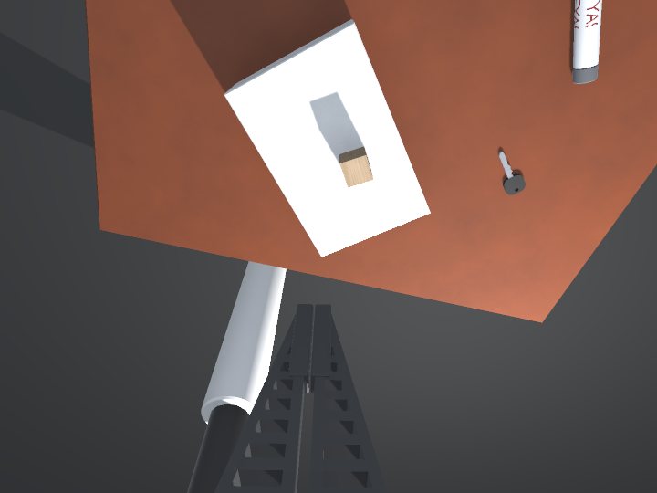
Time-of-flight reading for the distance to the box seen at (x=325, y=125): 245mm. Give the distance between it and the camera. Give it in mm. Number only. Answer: 245
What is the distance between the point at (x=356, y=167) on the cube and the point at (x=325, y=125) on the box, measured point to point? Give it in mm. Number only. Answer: 33
